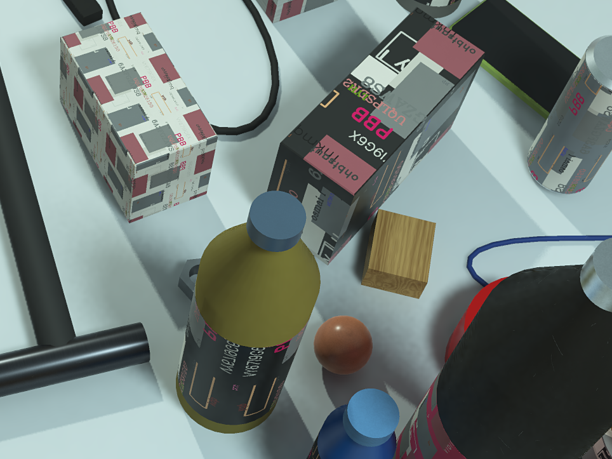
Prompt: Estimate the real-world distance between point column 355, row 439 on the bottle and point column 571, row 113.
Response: 32.2 centimetres

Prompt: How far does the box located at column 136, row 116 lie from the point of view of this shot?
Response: 84 centimetres

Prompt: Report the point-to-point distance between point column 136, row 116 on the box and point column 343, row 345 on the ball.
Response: 20.8 centimetres

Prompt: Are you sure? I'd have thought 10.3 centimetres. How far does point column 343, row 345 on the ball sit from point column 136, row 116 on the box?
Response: 20.8 centimetres

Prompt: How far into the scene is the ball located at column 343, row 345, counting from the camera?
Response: 81.8 centimetres

